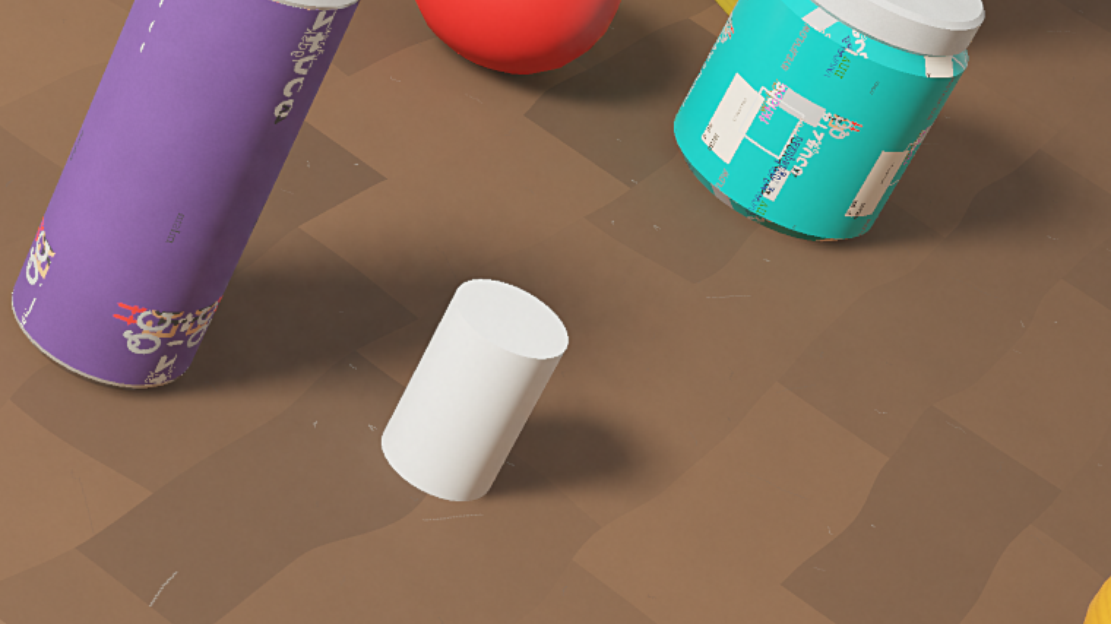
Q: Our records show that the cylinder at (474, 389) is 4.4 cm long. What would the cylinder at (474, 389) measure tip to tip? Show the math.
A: Real size ≈ 4.4 cm (given)
Answer: 4.4 cm
